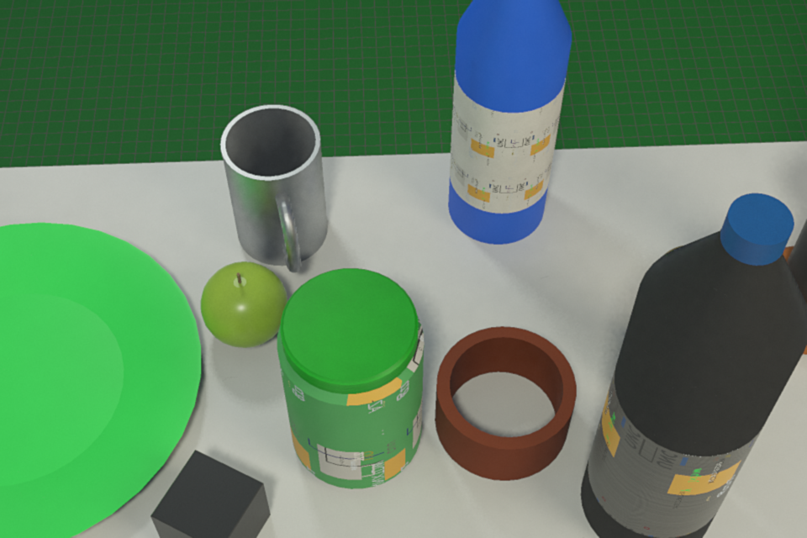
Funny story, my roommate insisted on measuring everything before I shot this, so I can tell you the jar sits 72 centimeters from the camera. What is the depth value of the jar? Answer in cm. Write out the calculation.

Distance ≈ 72.0 cm (as stated)
So the depth is 72.0 cm.
